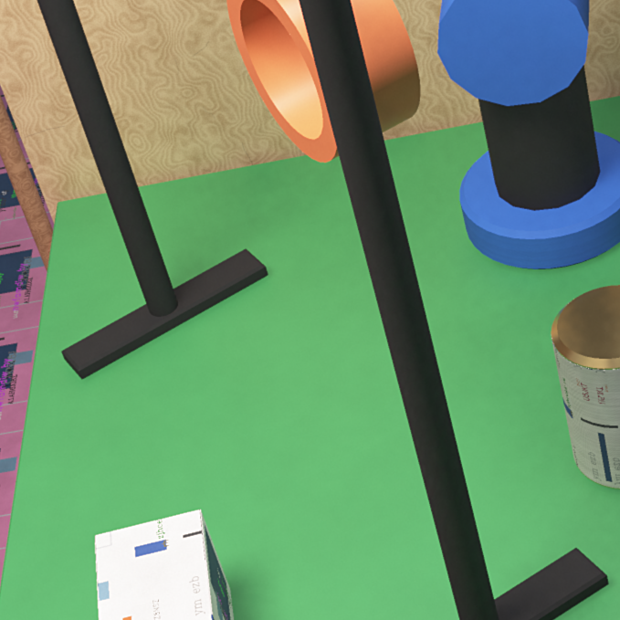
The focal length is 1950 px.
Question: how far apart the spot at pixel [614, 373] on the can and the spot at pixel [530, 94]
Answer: 24.2 cm

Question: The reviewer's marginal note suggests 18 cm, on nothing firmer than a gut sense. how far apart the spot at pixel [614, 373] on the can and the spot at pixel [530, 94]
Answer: 24.2 cm

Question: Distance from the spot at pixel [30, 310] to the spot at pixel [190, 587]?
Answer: 151.1 cm

